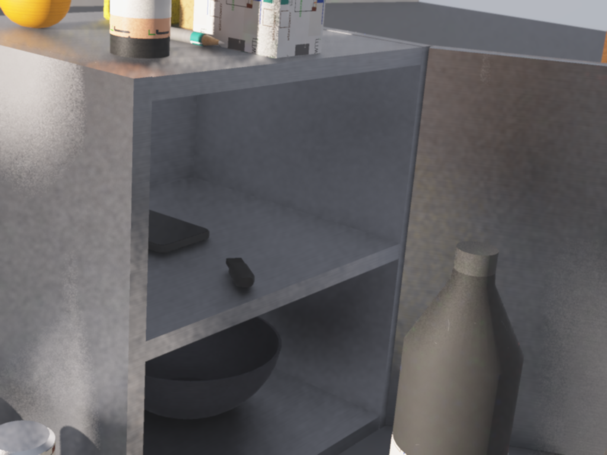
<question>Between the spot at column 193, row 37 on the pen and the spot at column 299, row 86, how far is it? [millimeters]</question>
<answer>228 mm</answer>
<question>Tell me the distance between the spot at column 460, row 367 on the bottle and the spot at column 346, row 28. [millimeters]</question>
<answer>4025 mm</answer>
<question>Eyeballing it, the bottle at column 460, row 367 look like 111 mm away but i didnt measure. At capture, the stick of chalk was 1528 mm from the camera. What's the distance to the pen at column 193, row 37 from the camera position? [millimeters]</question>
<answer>799 mm</answer>
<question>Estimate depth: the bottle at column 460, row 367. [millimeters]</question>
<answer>661 mm</answer>
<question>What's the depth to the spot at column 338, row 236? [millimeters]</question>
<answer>974 mm</answer>
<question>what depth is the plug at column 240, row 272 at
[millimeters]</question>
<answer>821 mm</answer>
